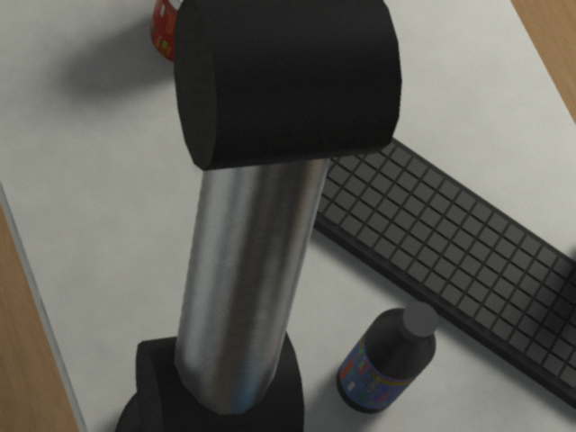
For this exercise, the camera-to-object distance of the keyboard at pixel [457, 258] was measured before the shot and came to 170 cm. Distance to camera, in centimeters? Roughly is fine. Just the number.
170
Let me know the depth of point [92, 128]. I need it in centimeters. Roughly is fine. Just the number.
169
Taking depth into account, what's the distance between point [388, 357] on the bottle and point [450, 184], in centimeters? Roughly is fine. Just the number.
36
